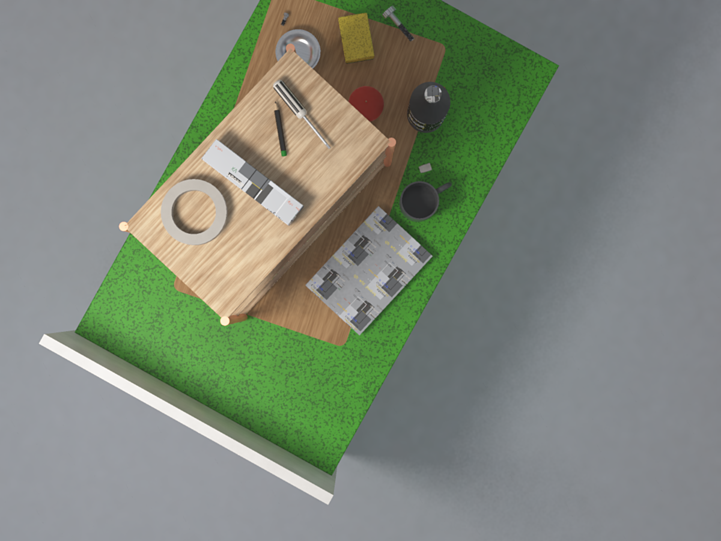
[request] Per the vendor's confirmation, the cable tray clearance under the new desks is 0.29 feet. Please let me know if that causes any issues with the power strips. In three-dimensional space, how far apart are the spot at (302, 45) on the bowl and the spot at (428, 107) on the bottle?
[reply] From the spot at (302, 45) on the bowl to the spot at (428, 107) on the bottle it is 1.2 feet.
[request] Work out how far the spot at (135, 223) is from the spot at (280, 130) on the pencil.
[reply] Taking depth into account, the spot at (280, 130) on the pencil and the spot at (135, 223) are 1 foot apart.
